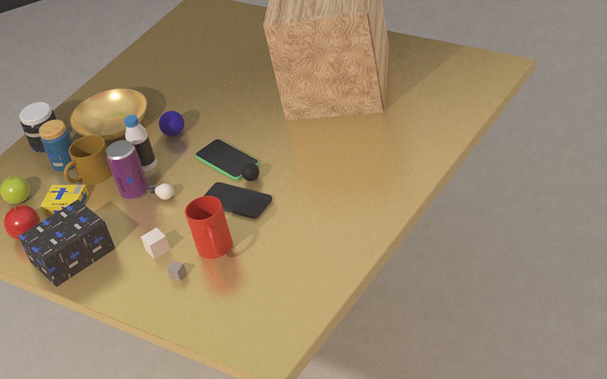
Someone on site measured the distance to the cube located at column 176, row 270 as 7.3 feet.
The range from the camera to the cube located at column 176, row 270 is 7.3 feet.
